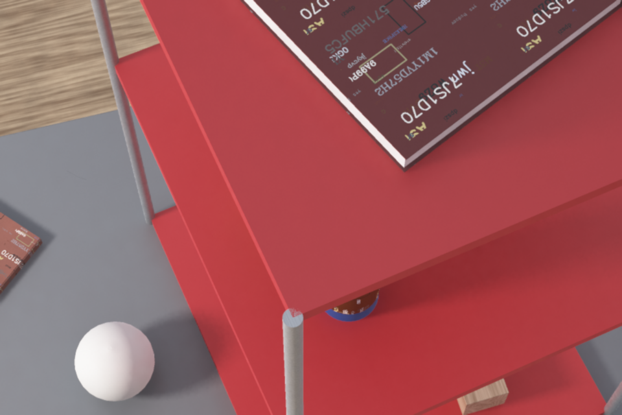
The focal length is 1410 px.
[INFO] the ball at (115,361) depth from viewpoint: 1.238 meters
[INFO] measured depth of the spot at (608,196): 1.05 meters
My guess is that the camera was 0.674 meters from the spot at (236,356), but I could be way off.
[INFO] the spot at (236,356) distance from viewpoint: 1.302 meters
